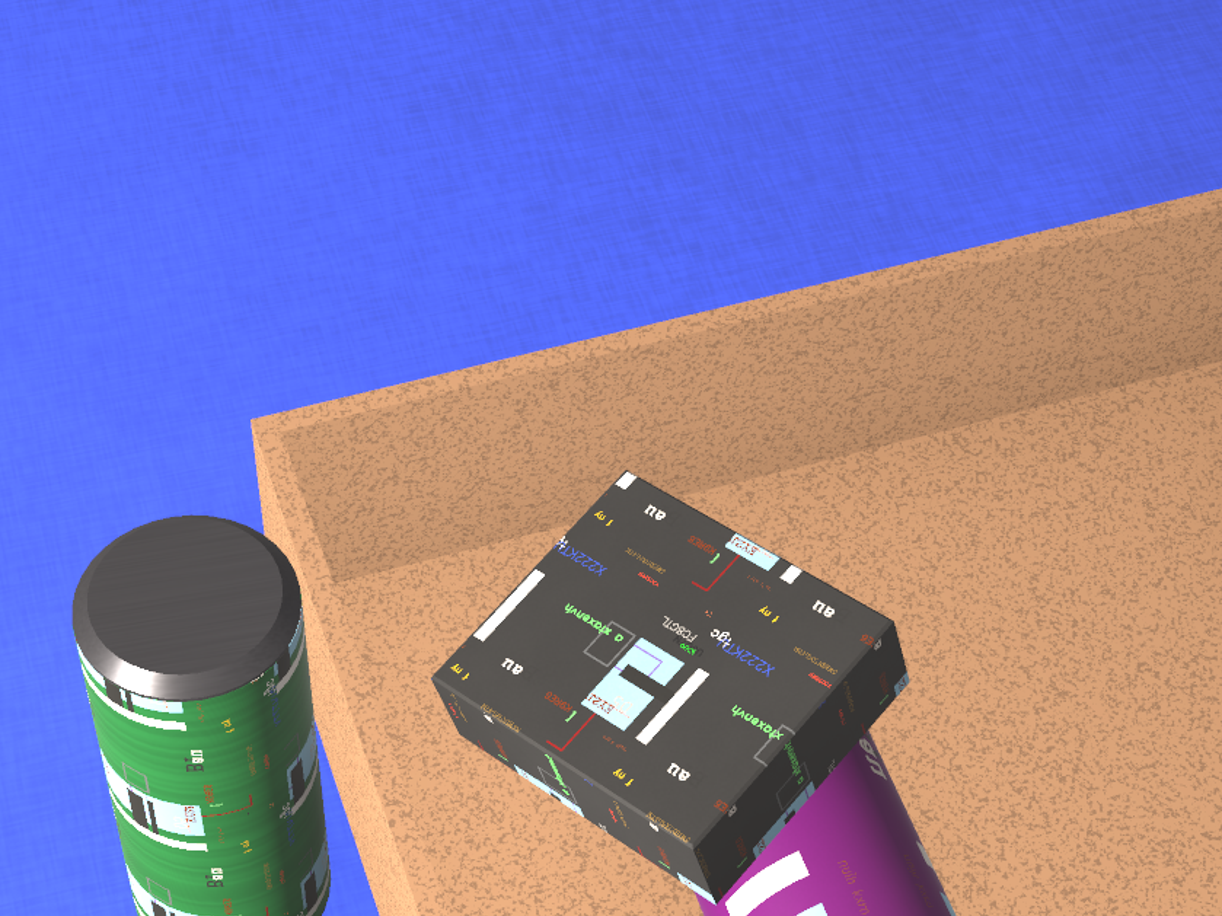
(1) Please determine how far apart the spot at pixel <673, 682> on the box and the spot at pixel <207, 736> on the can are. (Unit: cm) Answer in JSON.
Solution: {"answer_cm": 11.8}
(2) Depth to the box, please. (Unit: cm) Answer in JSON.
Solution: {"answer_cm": 67.2}
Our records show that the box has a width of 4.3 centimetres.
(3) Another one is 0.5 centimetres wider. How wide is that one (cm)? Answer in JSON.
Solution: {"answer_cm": 4.8}
